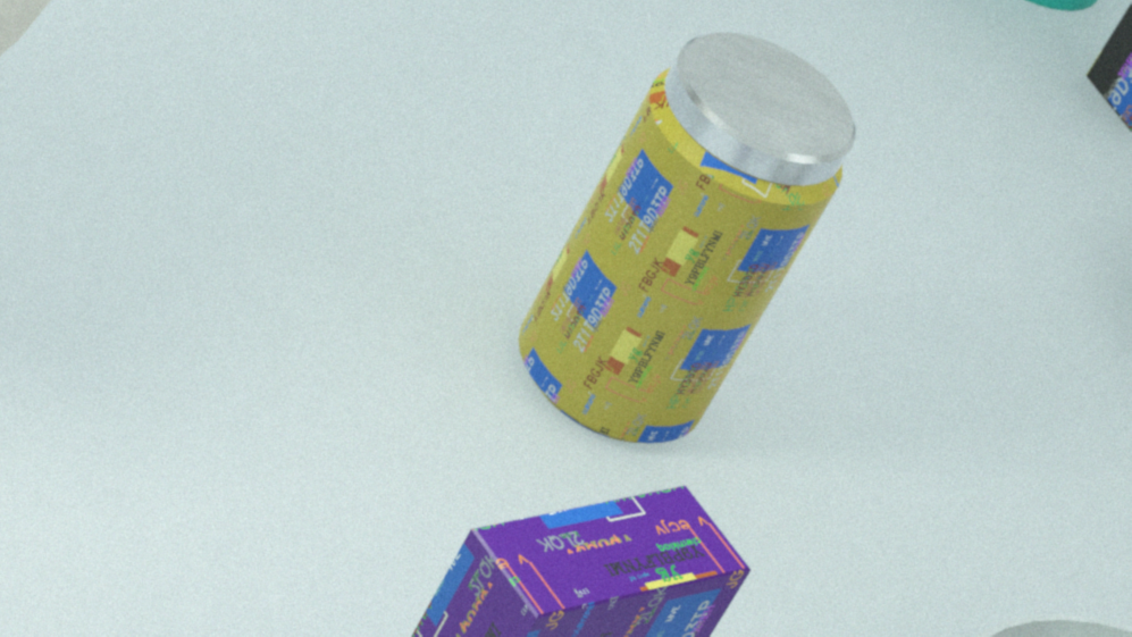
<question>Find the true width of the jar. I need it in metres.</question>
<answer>0.08 meters.</answer>
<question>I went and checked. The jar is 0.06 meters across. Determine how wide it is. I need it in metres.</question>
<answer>0.06 meters.</answer>
